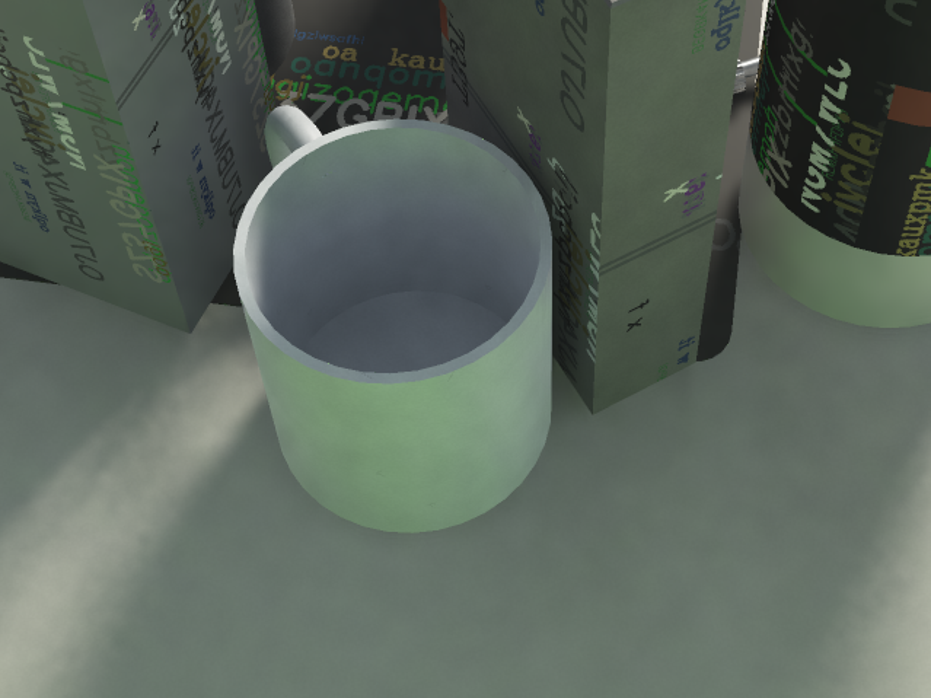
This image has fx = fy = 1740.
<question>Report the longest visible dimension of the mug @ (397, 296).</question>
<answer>I'd put the mug @ (397, 296) at 11.7 cm.</answer>
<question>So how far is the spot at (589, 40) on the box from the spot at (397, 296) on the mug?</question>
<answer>~17.2 cm</answer>
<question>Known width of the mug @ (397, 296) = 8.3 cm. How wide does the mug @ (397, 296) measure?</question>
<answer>8.3 cm wide.</answer>
